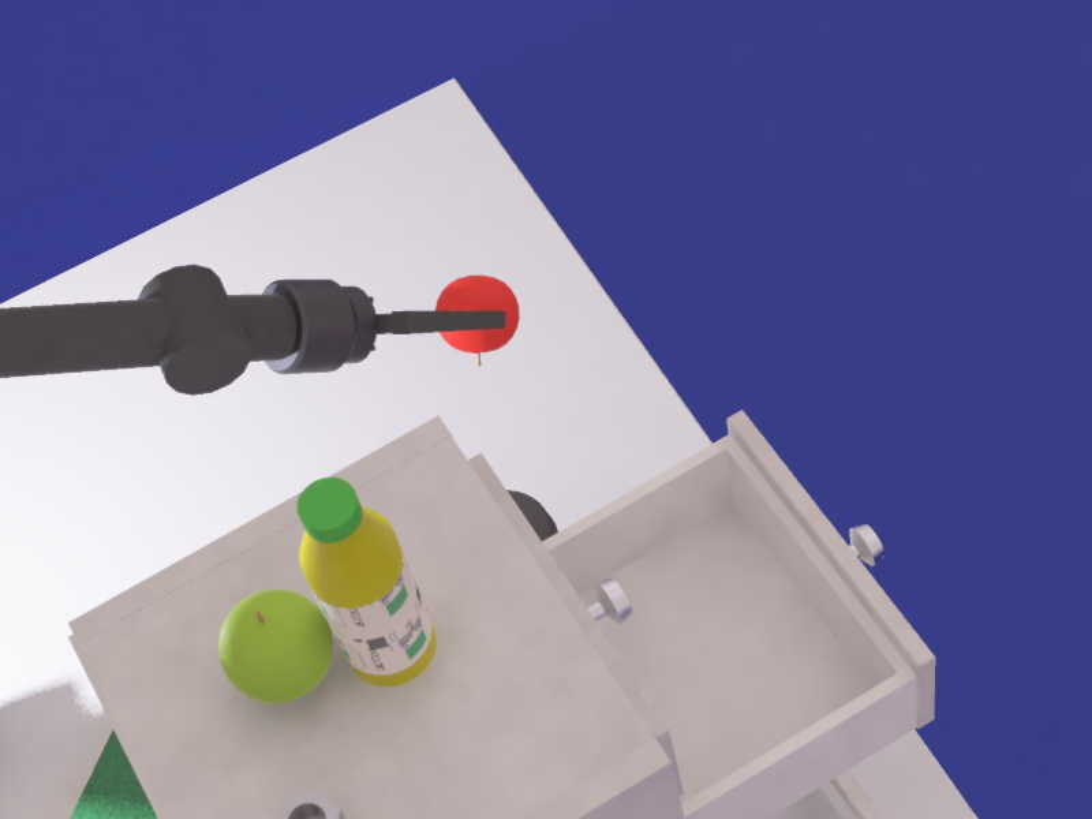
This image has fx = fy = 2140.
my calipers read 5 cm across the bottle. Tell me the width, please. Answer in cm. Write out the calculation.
Real size = 5.0 cm (as stated)
So the width is 5.0 cm.
